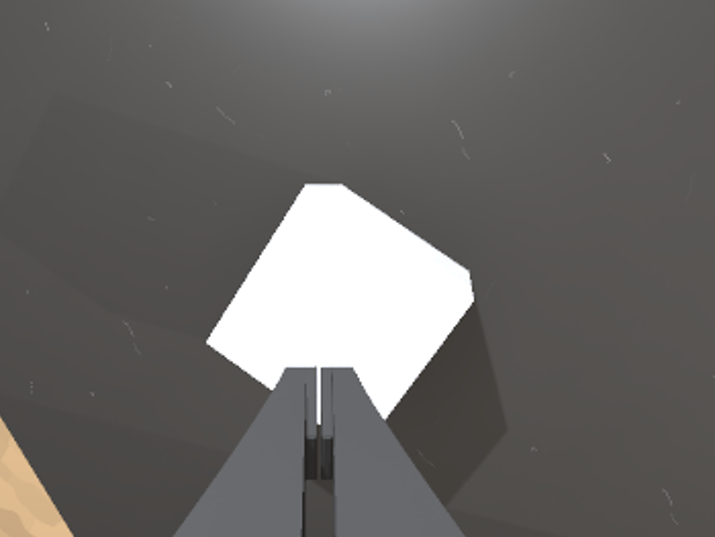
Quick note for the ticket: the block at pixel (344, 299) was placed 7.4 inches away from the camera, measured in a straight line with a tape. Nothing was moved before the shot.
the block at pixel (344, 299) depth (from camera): 7.4 inches
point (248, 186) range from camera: 9.9 inches
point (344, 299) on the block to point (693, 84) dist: 5.7 inches
